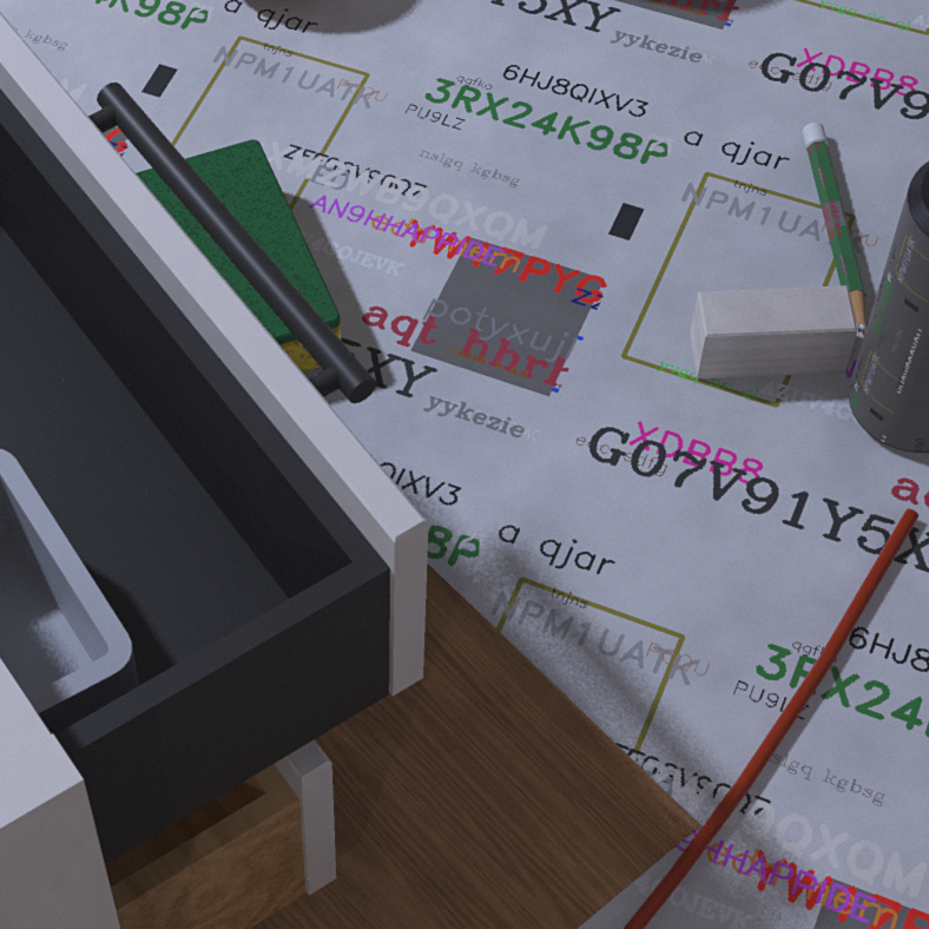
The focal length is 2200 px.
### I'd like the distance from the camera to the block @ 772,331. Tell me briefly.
That's 91.5 cm.

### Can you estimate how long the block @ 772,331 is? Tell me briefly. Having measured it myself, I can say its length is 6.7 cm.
6.7 cm.

